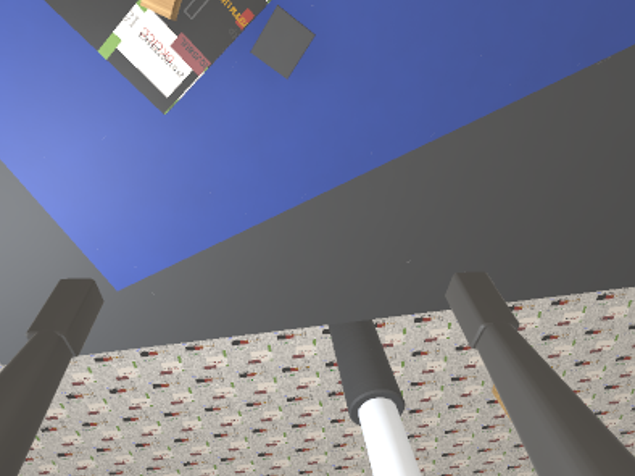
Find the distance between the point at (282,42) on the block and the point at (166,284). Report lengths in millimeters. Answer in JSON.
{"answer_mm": 320}
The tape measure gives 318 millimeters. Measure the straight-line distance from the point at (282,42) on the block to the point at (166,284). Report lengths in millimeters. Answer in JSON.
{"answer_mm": 318}
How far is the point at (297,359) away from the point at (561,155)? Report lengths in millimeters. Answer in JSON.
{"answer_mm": 1575}
